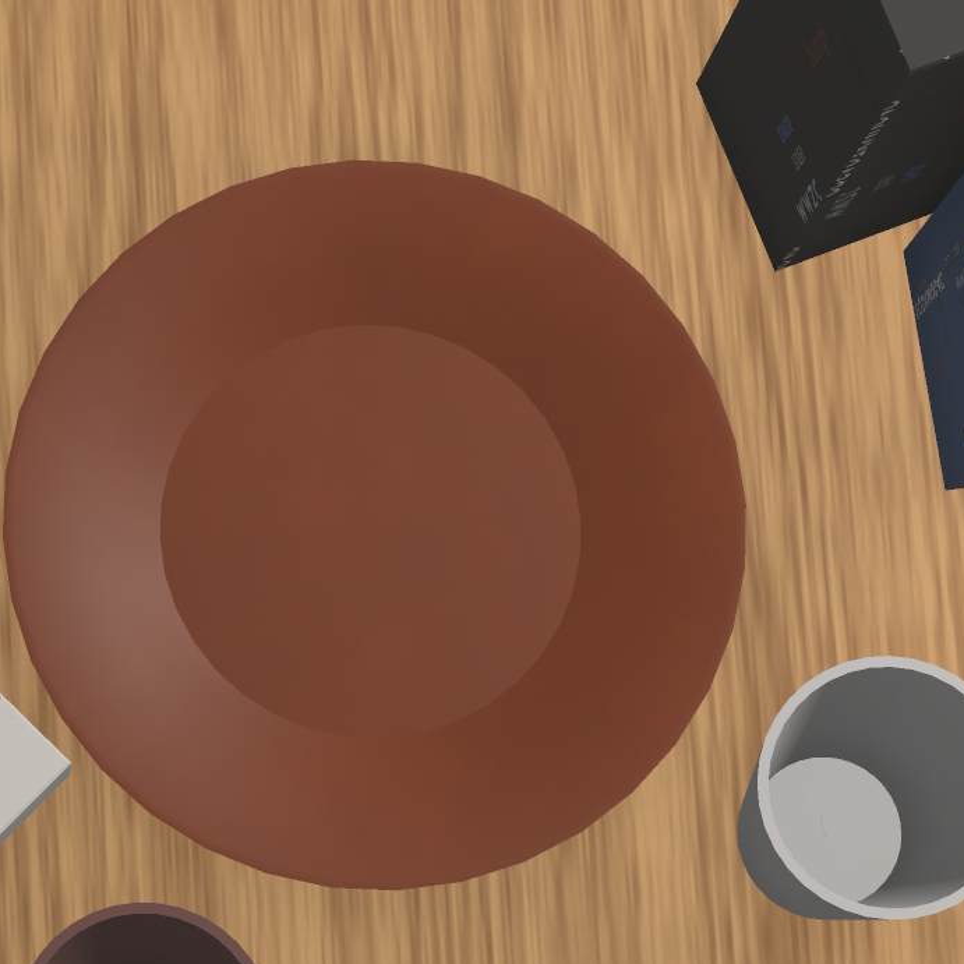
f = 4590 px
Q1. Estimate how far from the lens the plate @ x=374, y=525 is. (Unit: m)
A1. 1.35 m

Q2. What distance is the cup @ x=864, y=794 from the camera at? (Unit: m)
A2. 1.34 m

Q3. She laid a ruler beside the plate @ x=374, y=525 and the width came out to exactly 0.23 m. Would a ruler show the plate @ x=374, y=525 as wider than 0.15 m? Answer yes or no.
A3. yes

